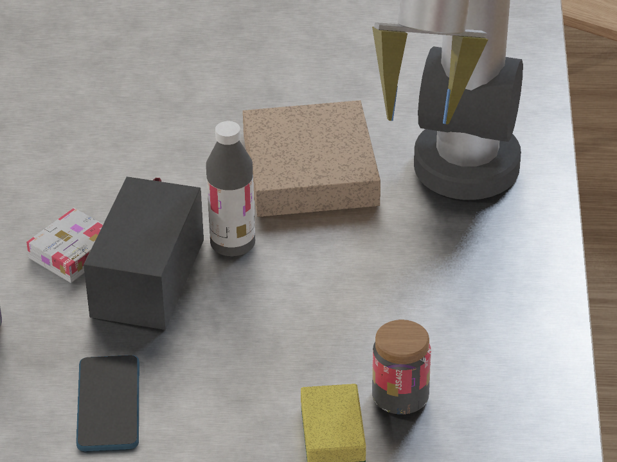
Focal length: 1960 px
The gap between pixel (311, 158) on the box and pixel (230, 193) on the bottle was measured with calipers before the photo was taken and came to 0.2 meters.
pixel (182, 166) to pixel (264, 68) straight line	0.3 meters
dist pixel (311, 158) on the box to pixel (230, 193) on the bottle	0.2 meters
